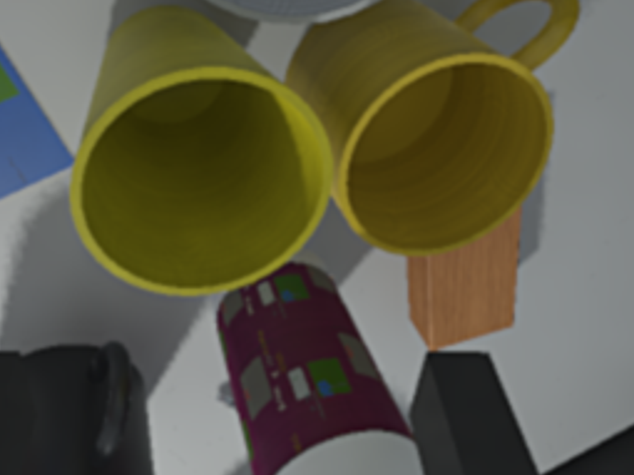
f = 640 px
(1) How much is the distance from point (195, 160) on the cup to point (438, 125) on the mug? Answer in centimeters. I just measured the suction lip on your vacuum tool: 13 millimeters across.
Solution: 12.6 cm
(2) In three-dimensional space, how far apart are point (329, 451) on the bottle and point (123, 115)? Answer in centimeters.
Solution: 15.5 cm
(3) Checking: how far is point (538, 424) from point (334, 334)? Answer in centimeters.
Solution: 28.9 cm
